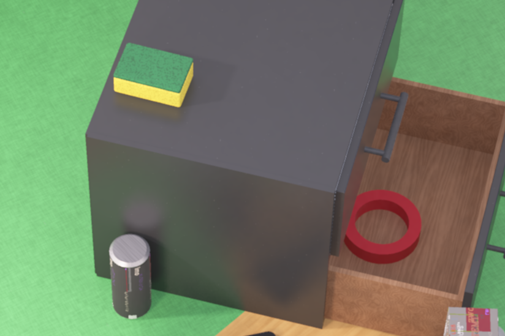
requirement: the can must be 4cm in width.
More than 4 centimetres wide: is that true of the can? yes
